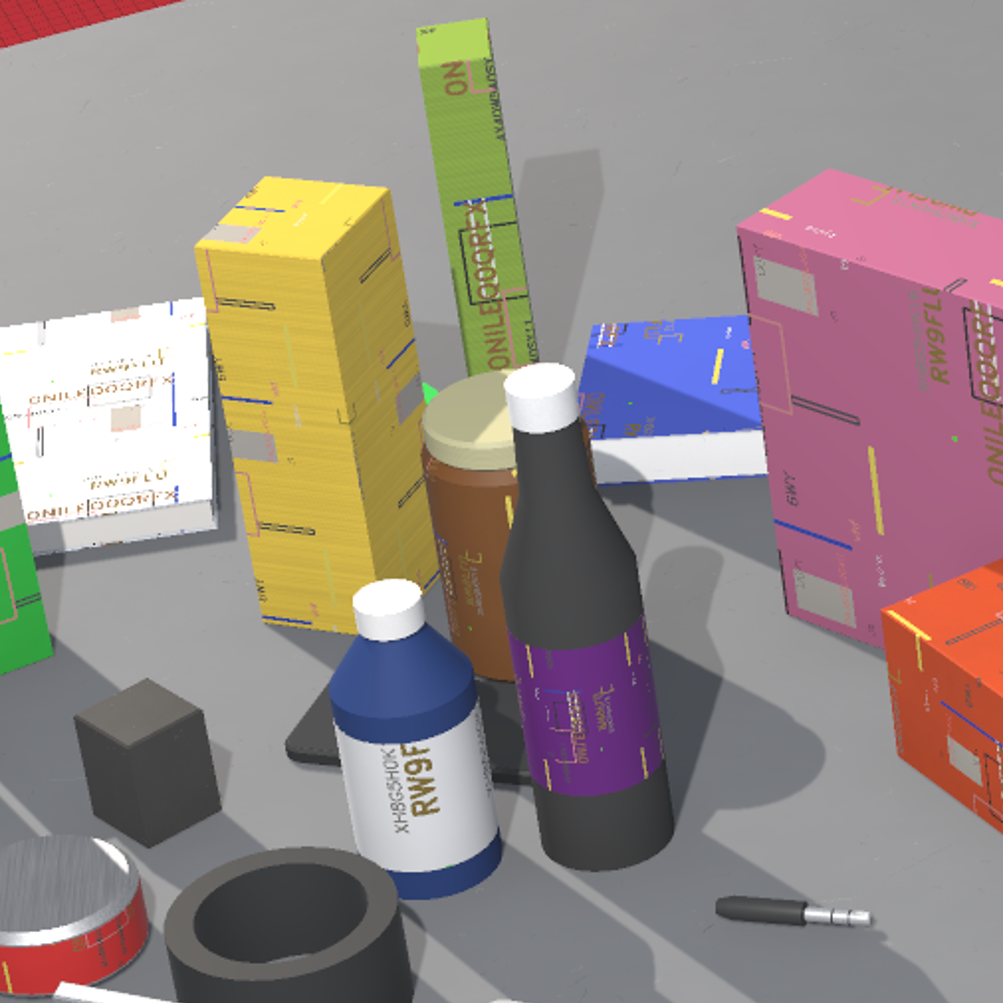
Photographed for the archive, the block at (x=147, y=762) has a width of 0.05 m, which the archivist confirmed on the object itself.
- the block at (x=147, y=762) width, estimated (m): 0.05
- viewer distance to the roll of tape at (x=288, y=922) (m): 2.2
